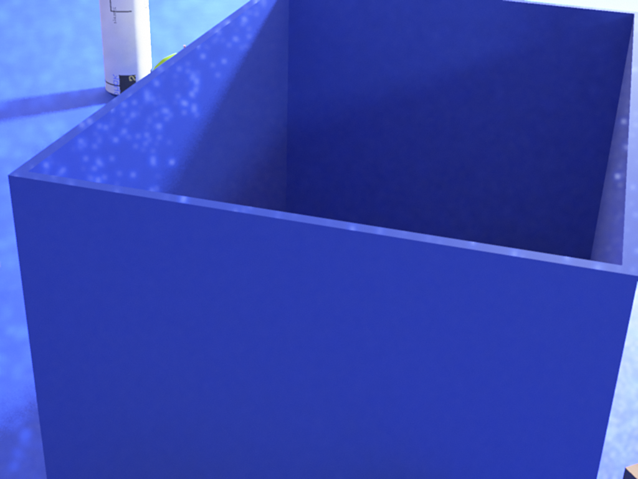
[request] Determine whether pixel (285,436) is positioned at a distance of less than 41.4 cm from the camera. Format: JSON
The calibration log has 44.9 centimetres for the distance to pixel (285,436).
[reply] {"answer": false}
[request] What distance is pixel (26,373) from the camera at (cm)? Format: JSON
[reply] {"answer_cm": 67.1}
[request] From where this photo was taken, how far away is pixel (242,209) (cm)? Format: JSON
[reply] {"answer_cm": 40.5}
